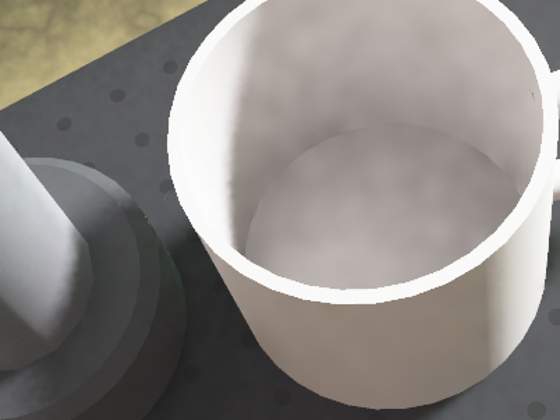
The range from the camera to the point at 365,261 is 31 centimeters.
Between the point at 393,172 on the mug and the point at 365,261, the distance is 3 centimeters.
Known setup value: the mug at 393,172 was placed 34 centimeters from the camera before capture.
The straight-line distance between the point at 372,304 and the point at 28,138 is 16 centimeters.
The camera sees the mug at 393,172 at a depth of 34 centimeters.
